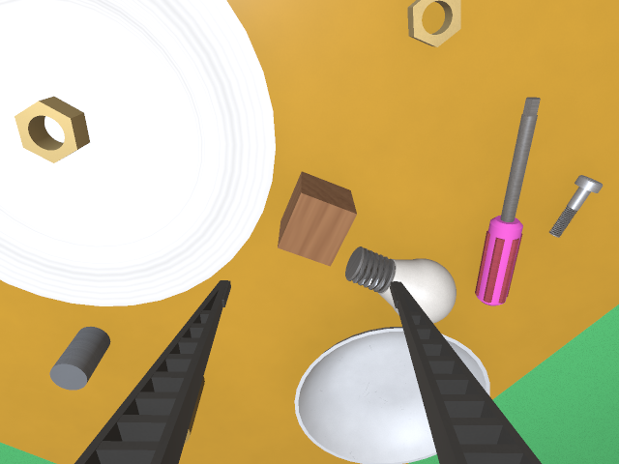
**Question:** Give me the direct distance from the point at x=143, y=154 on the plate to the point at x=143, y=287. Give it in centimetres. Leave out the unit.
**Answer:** 9.9

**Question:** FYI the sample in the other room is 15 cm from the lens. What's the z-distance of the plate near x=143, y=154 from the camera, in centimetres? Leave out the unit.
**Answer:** 26.7

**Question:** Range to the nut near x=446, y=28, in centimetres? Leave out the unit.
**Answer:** 22.9

